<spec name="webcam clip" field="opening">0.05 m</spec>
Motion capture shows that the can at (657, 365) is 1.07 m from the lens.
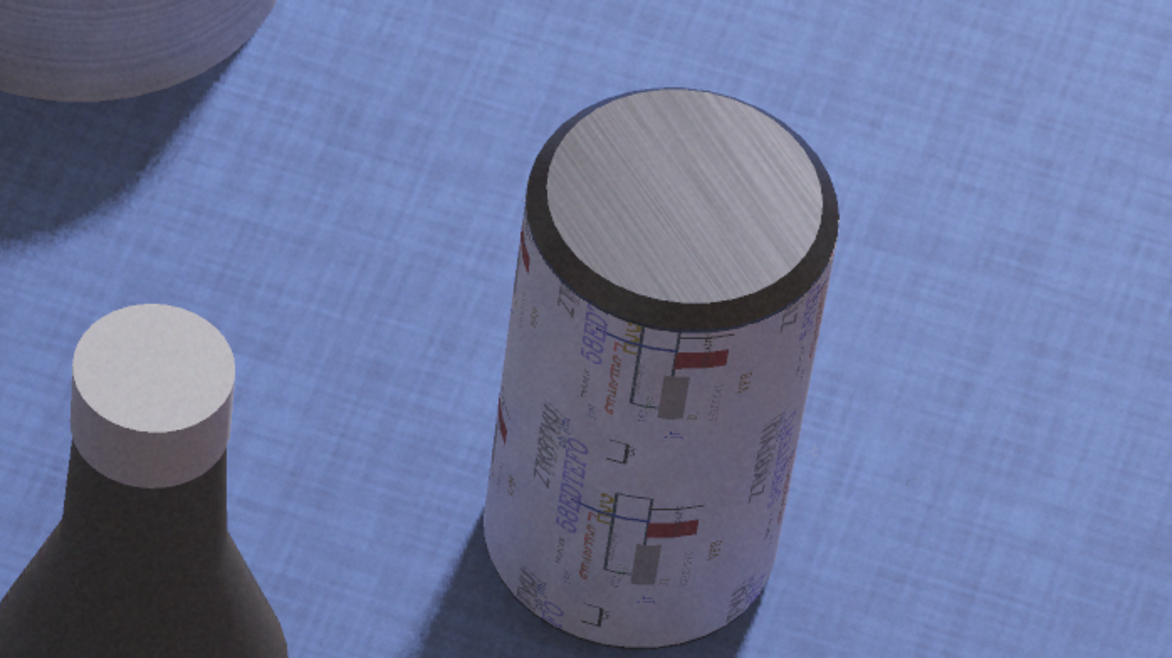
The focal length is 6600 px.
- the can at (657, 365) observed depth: 1.07 m.
